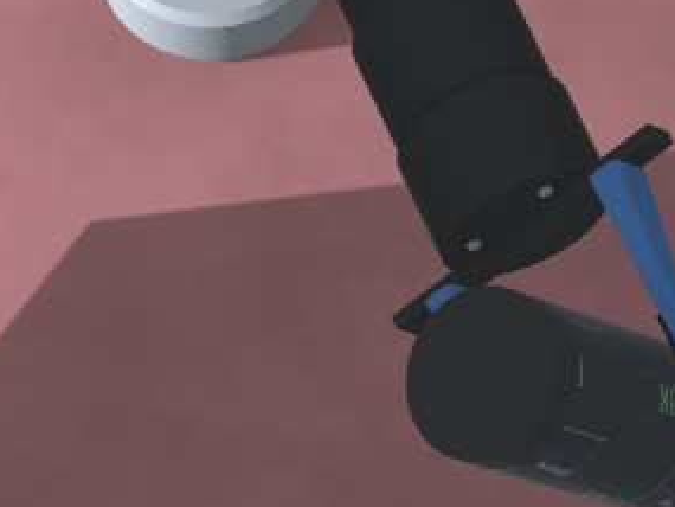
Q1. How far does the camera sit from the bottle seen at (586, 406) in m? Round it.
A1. about 2.2 m

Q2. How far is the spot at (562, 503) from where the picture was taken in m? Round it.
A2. about 2.6 m

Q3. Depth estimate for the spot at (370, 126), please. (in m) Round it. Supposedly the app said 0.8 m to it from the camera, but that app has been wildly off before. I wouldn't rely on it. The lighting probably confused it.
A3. about 2.7 m

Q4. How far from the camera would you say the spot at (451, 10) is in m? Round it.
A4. about 2.3 m

